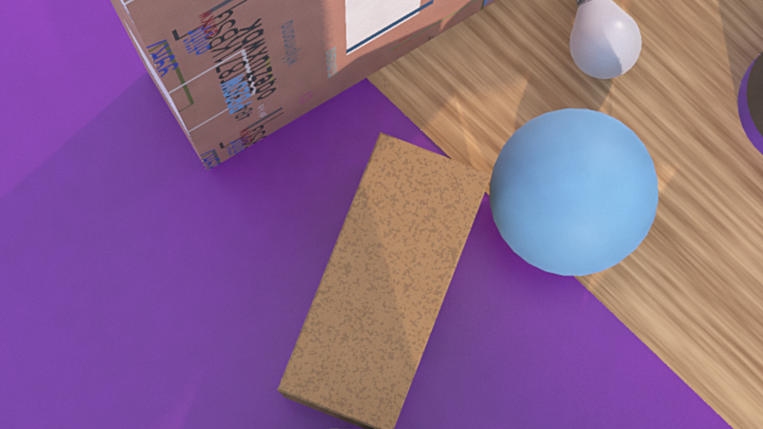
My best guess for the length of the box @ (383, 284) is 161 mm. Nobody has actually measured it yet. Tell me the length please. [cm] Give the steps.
Distance ≈ 55.9 cm
Edge pixels: (333, 415), (434, 152)
Size in the image = sqrt((434 - 333)^2 + (415 - 152)^2) = 282 px
Focal length ≈ 1470 px
True size = distance * size in the image / focal length = 55.9 * 282 / 1470 = 10.7 cm
